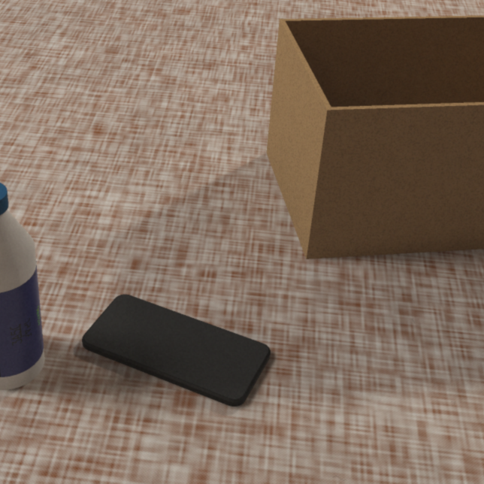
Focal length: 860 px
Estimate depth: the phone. 73.2 centimetres.
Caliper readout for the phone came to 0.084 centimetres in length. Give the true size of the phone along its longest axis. Roughly 15.2 centimetres. The 0.084 centimetres figure must have the wrong number or unit.
